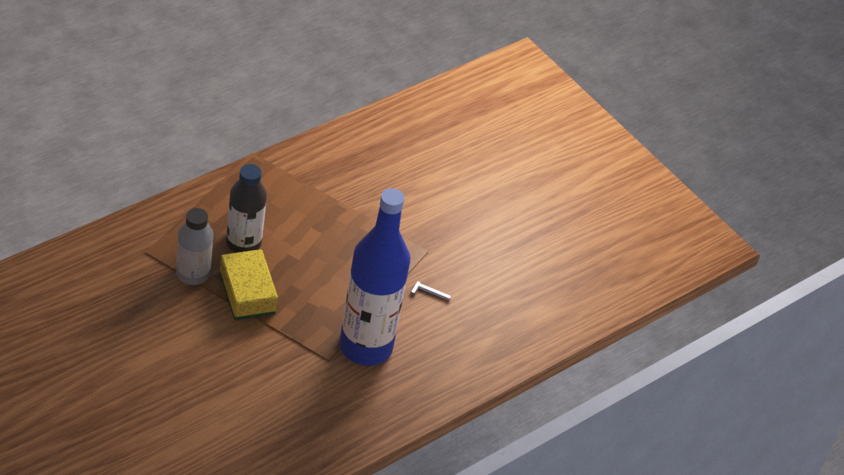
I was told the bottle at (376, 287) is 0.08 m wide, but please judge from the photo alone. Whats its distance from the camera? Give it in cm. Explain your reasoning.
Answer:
Physical size: about 7.4 cm
Edge pixels: (351, 271), (405, 282)
Size in pixels = sqrt((405 - 351)^2 + (282 - 271)^2) = 55 px
Focal length: about 1900 px
Depth = focal length * physical size / size in pixels = 1900 * 7.4 / 55 = 255.6 cm
